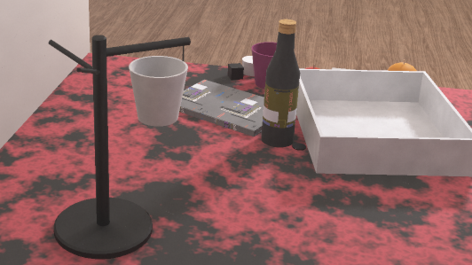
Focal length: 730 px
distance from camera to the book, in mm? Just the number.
1458
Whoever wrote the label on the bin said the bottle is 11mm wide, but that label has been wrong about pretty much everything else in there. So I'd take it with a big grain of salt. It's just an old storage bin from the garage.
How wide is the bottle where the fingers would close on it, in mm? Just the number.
58
